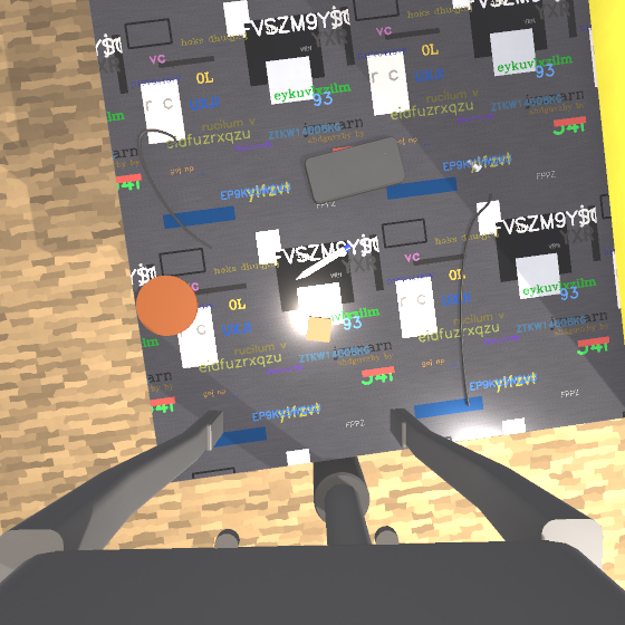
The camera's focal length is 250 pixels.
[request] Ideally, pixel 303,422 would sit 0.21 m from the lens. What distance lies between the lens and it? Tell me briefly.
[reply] 0.411 m from the camera.
